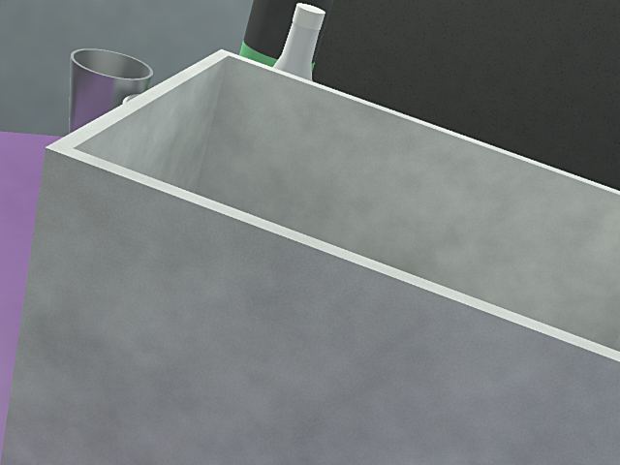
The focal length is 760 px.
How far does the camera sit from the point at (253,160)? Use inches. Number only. 24.2
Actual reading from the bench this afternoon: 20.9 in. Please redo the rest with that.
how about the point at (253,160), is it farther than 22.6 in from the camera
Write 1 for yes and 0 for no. 0
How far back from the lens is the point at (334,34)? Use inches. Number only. 132
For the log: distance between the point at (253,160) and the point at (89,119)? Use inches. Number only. 9.4
